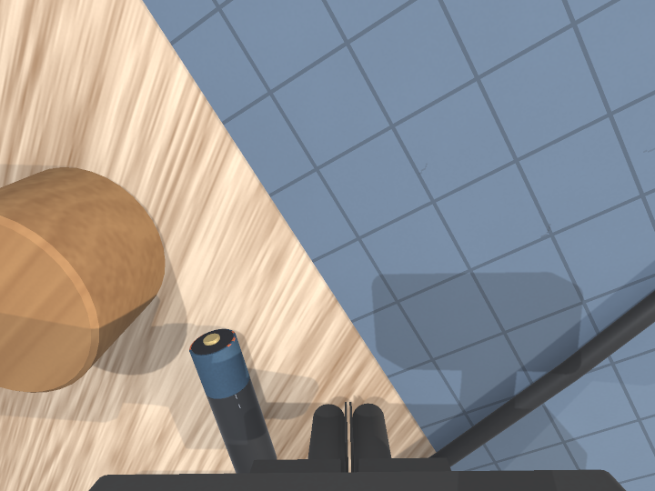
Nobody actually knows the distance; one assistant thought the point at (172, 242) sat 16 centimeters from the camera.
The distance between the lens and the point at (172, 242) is 14.5 centimeters.
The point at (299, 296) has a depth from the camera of 14.6 centimeters.
